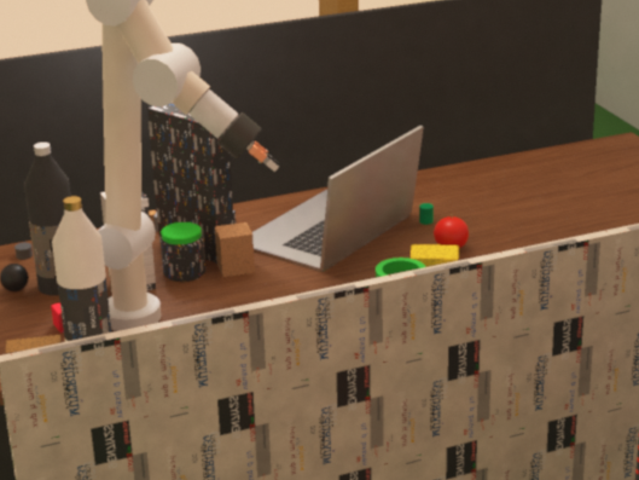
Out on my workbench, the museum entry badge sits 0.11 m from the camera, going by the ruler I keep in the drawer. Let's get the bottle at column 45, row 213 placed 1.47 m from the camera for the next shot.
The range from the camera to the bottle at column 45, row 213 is 2.61 m.
